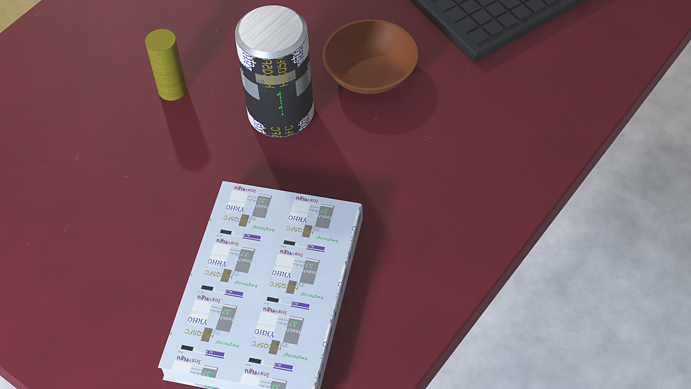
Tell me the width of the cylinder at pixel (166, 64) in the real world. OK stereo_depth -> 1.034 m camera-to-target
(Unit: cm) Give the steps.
Depth: about 103.4 cm (given)
Edges: (152, 68), (180, 61)
Size in the image = sqrt((180 - 152)^2 + (68 - 61)^2) = 29 px
Focal length: about 1060 px
True size = depth * size in the image / focal length = 103.4 * 29 / 1060 = 2.8 cm
